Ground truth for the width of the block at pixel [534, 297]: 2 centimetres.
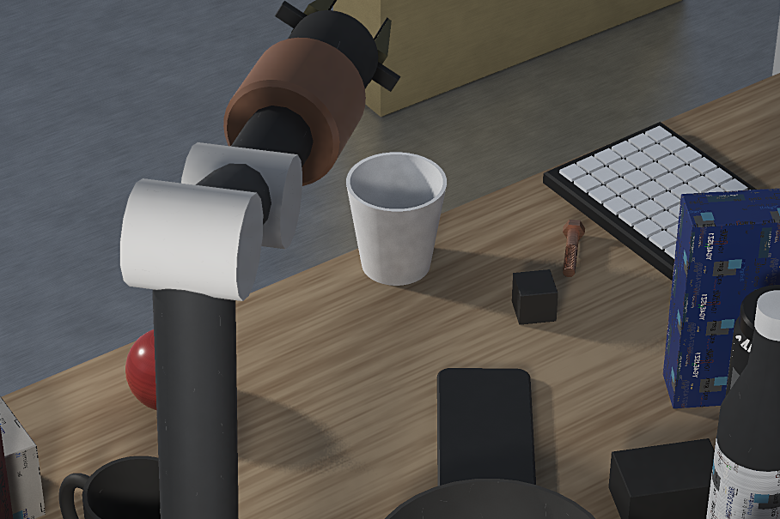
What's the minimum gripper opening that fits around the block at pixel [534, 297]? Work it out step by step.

Actual size = 2.0 cm, as given
There's nothing to calculate: the width is 2.0 cm.
